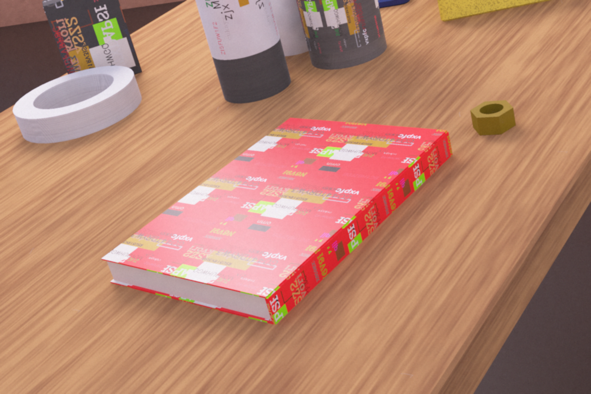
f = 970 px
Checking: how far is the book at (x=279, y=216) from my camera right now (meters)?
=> Roughly 0.587 metres.
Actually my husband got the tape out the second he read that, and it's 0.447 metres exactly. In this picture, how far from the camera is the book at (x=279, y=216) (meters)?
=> 0.447 metres.
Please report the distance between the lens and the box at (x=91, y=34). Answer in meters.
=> Roughly 0.711 metres.
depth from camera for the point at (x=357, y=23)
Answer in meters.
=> Roughly 0.624 metres.
